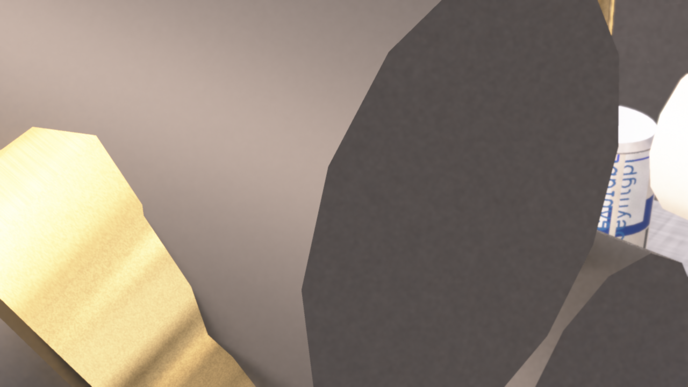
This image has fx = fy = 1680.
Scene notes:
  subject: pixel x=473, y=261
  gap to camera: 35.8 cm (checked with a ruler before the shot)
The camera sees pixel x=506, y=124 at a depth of 35.1 cm.
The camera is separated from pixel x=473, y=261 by 35.8 cm.
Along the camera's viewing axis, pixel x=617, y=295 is 51.9 cm out.
